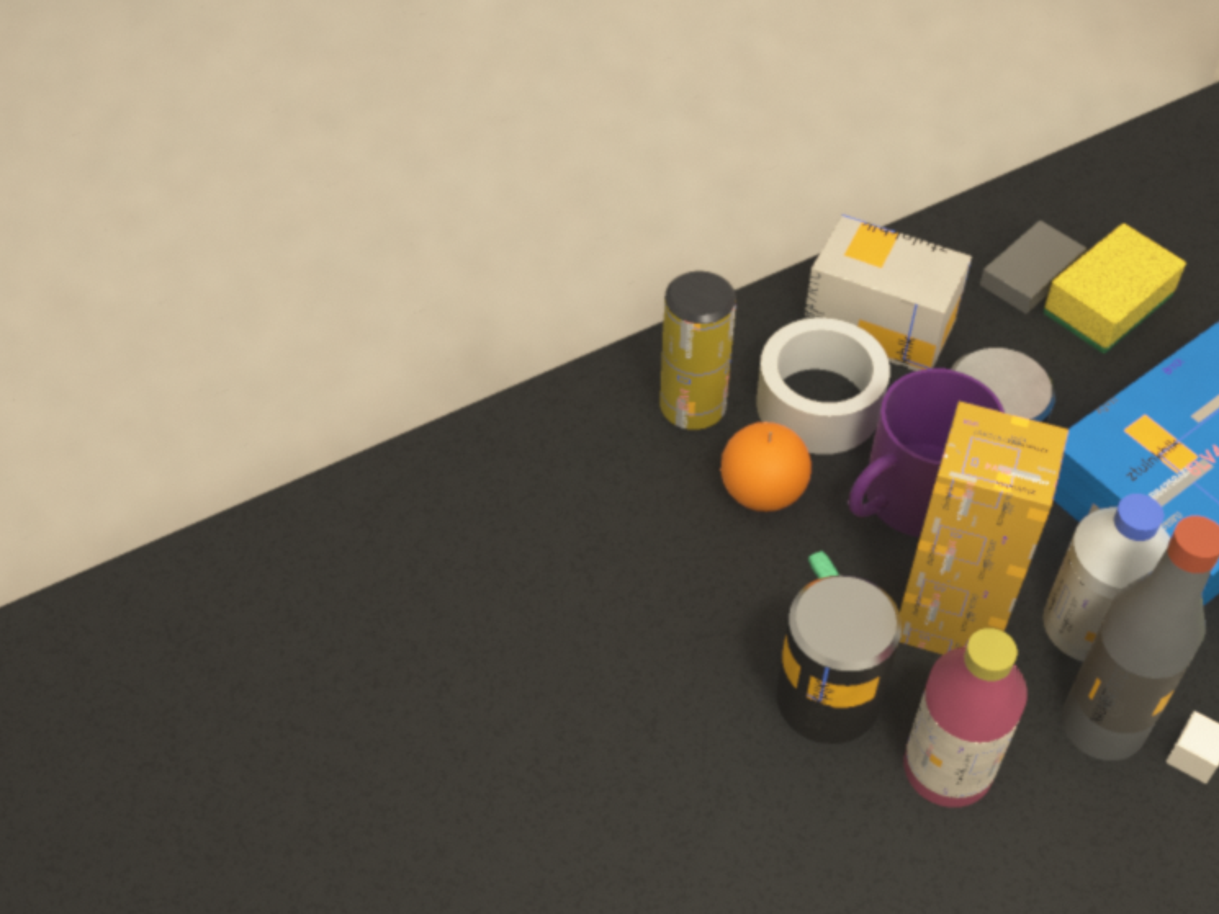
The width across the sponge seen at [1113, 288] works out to 7.3 centimetres.
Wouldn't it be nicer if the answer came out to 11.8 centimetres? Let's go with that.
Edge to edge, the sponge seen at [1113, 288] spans 7.3 centimetres.
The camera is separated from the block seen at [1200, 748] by 111 centimetres.
